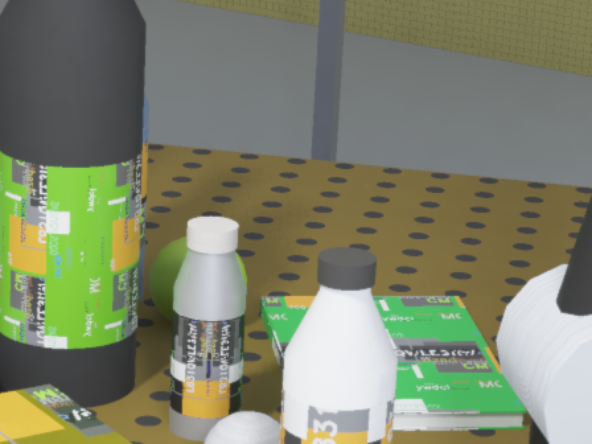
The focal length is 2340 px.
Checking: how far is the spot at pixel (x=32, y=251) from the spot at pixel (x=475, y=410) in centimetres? ~28.7 centimeters.
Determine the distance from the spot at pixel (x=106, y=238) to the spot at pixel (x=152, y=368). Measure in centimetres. ~13 centimeters.
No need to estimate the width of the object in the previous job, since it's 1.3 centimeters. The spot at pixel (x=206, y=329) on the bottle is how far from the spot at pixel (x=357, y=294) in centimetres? ~21.5 centimeters.
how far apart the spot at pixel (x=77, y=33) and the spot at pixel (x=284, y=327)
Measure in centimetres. ~28.8 centimeters.
